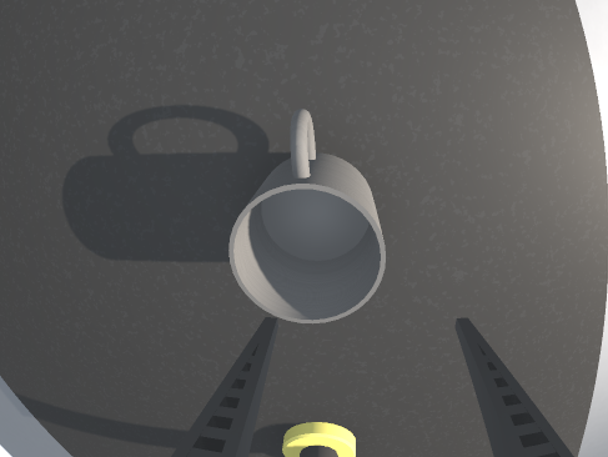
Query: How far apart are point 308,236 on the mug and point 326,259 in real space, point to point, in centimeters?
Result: Around 2.4 centimeters.
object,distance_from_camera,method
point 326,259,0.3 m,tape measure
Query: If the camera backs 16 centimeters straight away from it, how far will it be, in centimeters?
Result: That would be 46 centimeters.
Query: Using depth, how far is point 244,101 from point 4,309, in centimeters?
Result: 45.8 centimeters
